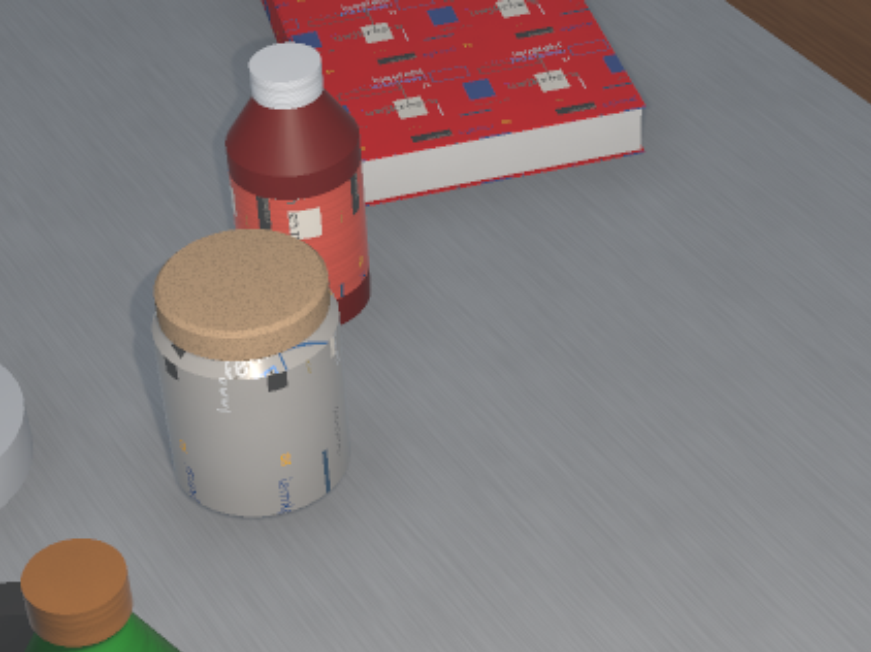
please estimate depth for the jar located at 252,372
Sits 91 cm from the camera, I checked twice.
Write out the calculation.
Depth = 91.0 cm (as stated)
There's nothing to calculate: the depth is 91.0 cm.
